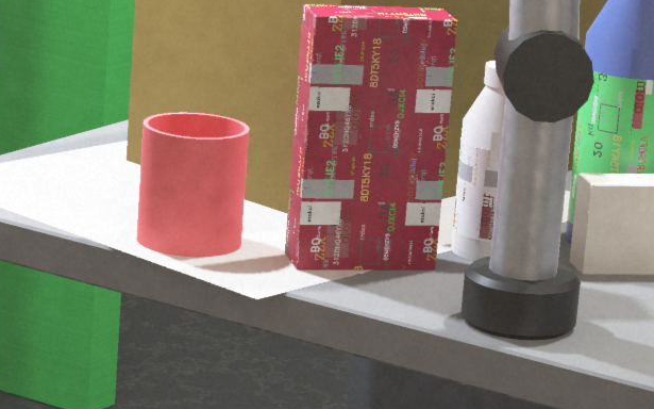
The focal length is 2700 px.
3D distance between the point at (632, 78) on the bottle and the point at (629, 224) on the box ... 10 centimetres
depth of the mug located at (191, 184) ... 177 centimetres
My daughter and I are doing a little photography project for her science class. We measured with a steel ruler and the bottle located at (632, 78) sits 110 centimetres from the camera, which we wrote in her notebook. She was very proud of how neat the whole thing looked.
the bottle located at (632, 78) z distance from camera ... 110 centimetres
